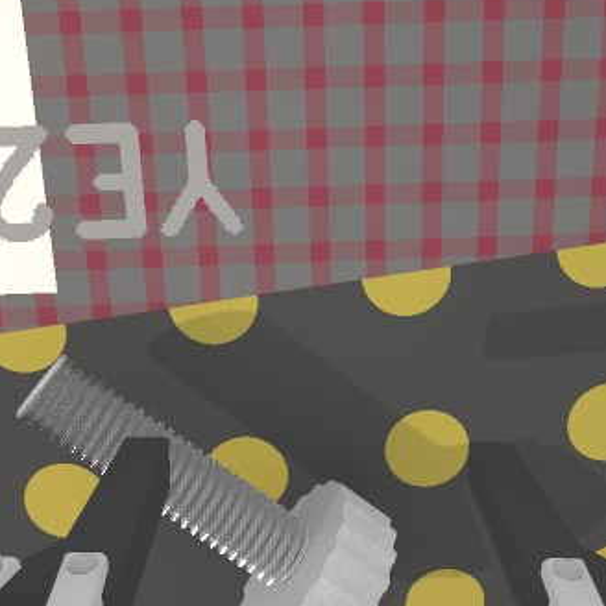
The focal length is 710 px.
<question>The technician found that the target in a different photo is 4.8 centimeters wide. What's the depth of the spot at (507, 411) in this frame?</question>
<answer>Roughly 21.5 centimeters.</answer>
